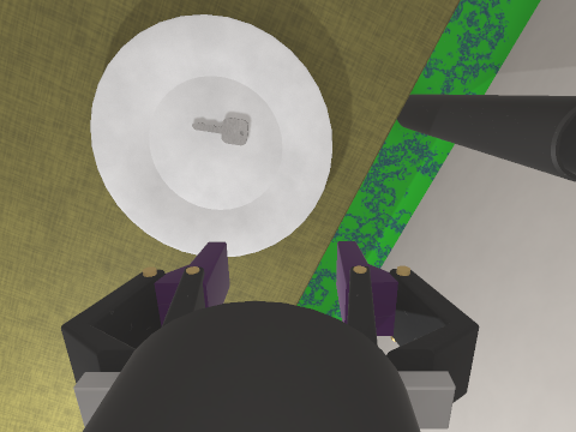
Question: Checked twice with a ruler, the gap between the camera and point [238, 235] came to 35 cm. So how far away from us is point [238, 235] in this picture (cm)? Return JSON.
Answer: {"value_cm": 35}

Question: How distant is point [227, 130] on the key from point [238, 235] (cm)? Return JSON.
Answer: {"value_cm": 9.9}

